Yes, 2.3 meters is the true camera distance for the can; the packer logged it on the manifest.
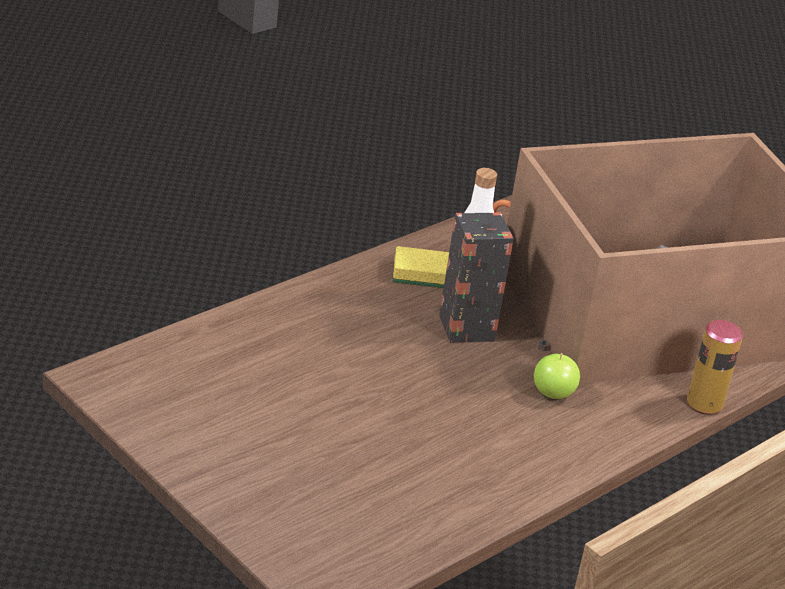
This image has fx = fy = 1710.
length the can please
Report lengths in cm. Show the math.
Depth ≈ 230.0 cm (given)
Endpoints: (701, 412), (727, 320)
Size in the image = √((727 - 701)² + (412 - 320)²) = 96 px
Real size = depth · size in the image / focal length = 230.0 · 96 / 1710 = 12.9 cm
